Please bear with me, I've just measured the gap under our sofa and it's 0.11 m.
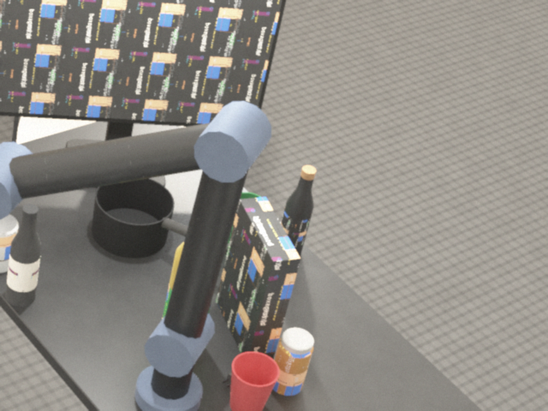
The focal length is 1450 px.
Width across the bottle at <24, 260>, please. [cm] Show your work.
Distance from the camera ≈ 284.8 cm
Opposite edges: (10, 253), (39, 257)
Size in the image = √((39 - 10)² + (257 - 253)²) = 29 px
Real size = distance from the camera × size in the image / focal length = 284.8 × 29 / 1450 = 5.7 cm
